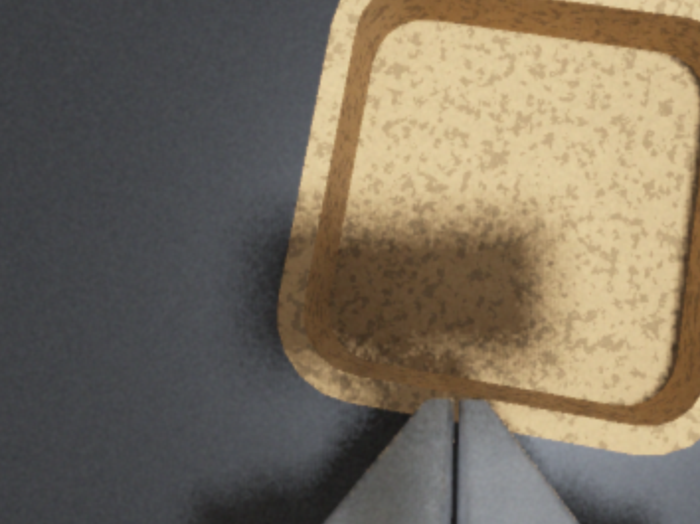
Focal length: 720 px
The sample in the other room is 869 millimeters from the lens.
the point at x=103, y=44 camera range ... 191 millimeters
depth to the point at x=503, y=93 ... 168 millimeters
